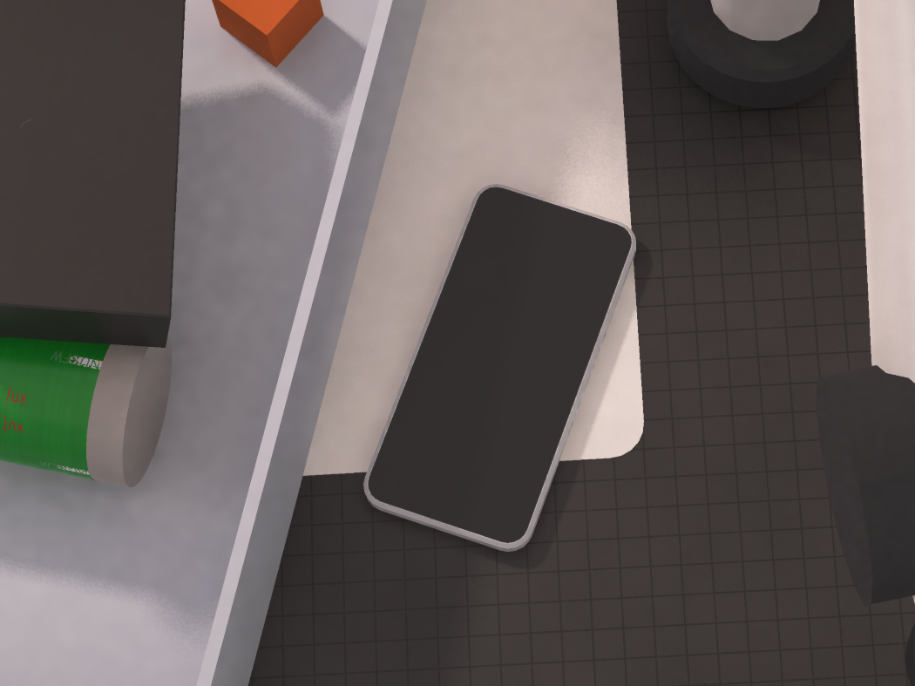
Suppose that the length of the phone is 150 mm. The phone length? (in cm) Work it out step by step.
Physical size ≈ 15.0 cm (from the question)
So the length is 15.0 cm.
